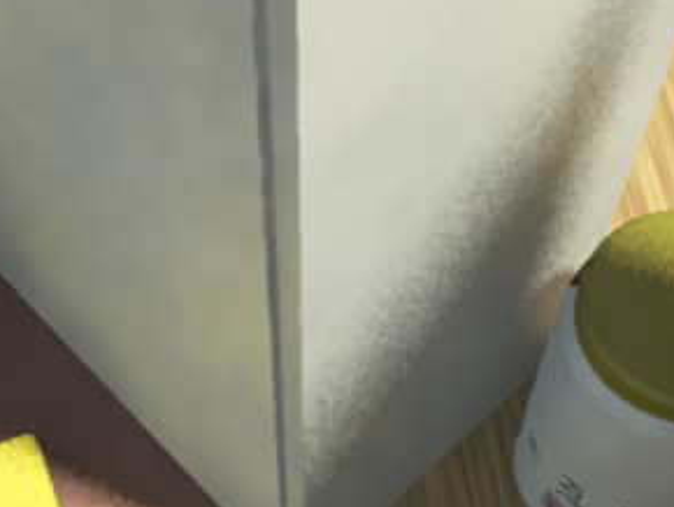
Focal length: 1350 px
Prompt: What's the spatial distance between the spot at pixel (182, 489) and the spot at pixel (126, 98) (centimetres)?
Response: 26.1 cm

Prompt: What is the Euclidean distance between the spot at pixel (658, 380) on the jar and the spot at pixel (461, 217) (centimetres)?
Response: 9.3 cm

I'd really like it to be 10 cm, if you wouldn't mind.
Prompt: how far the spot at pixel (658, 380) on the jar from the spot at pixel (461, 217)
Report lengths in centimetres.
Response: 9.3 cm

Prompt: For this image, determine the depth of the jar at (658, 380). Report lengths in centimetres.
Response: 41.7 cm

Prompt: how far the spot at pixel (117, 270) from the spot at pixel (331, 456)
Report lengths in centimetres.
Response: 9.1 cm

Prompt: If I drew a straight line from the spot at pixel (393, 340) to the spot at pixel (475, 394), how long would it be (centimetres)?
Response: 12.9 cm

